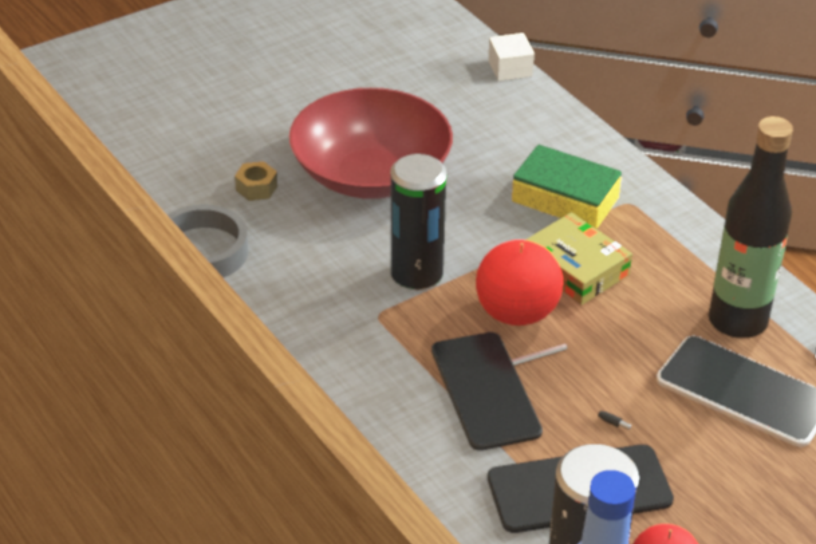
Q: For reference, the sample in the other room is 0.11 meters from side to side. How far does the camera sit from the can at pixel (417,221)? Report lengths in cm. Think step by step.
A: True size ≈ 5.1 cm
Edges: (390, 222), (444, 222)
Size in the image = 444 − 390 = 54 px
Focal length ≈ 1720 px
Distance = focal length × true size ÷ size in the image = 1720 × 5.1 ÷ 54 = 162.4 cm
